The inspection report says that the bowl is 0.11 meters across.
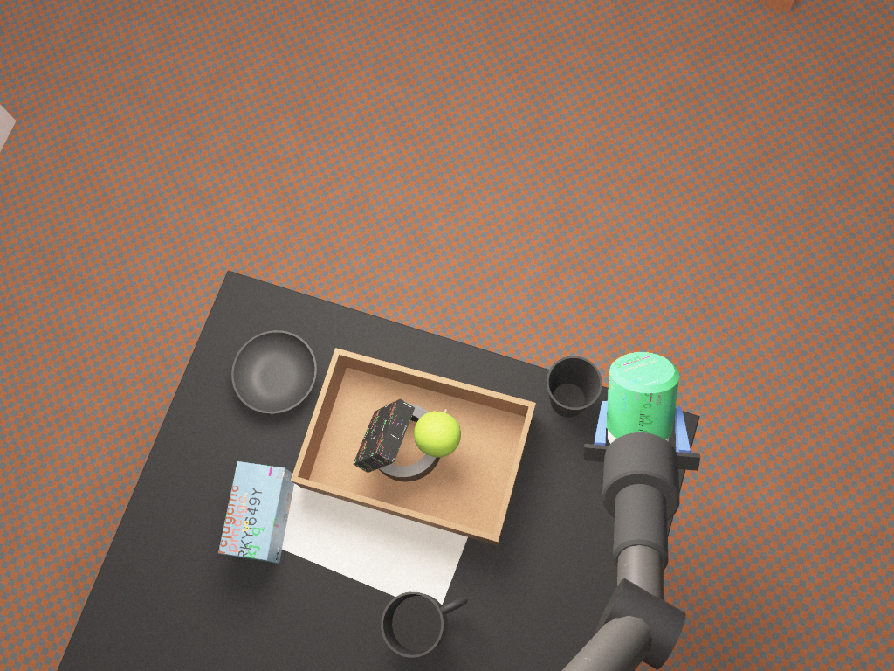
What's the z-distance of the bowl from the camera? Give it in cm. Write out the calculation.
Real size ≈ 11.0 cm (your figure)
Edges: (243, 402), (304, 342)
Size in the image = √((304 - 243)² + (402 - 342)²) = 86 px
Focal length ≈ 910 px
Distance from the camera = focal length · real size / size in the image = 910 · 11.0 / 86 = 116.4 cm
